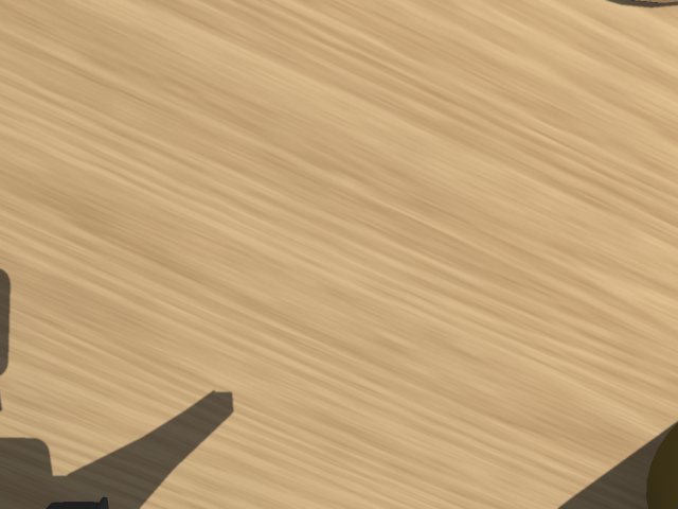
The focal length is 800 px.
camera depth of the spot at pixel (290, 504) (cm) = 30
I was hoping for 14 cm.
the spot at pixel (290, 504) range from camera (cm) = 30
